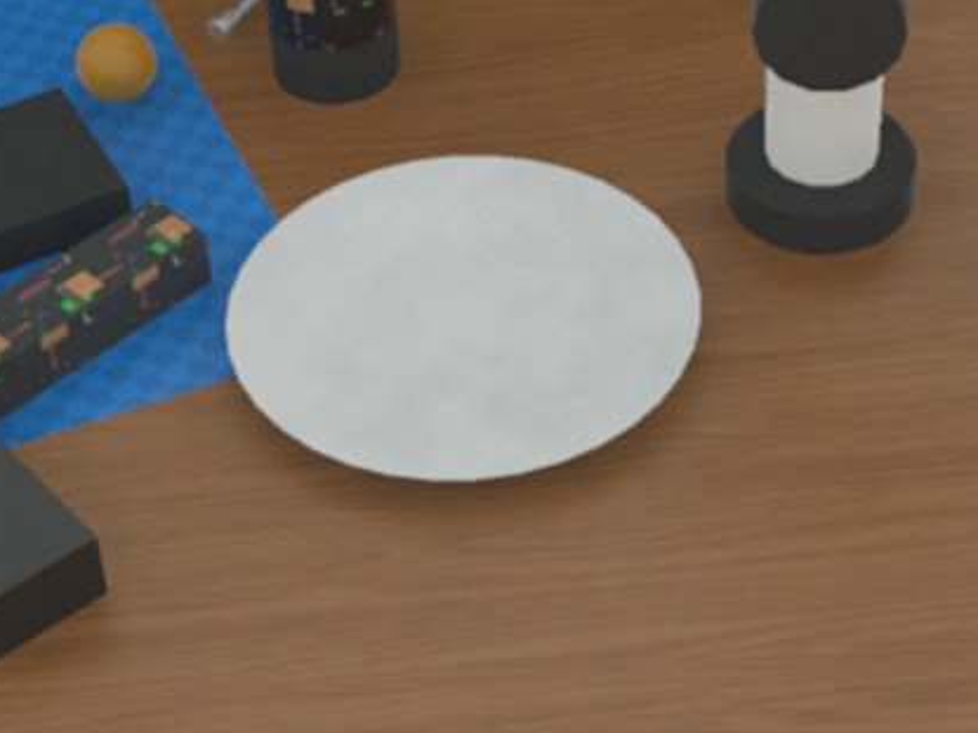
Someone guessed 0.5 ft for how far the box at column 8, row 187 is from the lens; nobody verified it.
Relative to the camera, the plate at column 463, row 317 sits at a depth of 5.1 ft.
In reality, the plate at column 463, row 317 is 0.8 ft wide.
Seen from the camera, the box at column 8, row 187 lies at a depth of 5.3 ft.
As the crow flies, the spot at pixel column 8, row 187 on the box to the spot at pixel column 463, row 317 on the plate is 0.9 ft.
